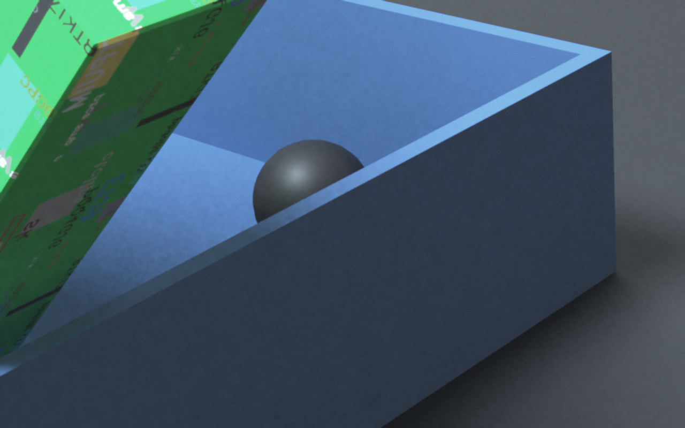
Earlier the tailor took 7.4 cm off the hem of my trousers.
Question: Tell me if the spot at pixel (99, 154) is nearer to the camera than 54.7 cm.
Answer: Yes.

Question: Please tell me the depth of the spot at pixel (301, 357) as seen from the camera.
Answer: 46.7 cm.

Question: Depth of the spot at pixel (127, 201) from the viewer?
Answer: 64.4 cm.

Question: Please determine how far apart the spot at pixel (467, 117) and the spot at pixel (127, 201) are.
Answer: 18.3 cm.

